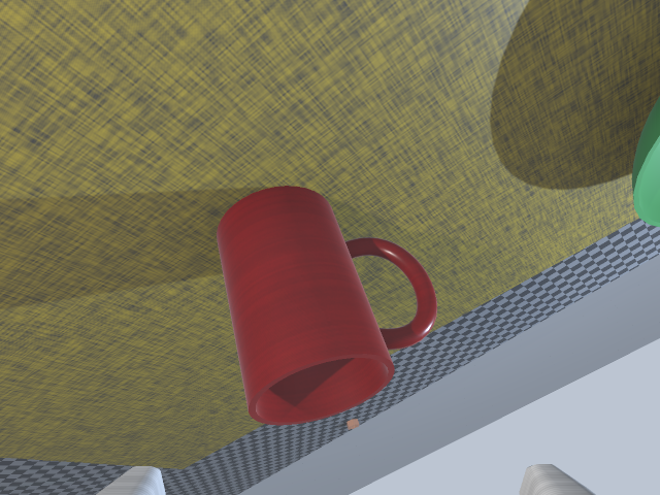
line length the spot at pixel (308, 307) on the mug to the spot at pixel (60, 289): 145 mm
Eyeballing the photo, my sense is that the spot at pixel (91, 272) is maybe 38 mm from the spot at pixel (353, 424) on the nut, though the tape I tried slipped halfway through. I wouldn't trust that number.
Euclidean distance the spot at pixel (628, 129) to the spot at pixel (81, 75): 288 mm
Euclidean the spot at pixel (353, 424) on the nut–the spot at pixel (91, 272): 384 mm
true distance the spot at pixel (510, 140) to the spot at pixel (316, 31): 133 mm
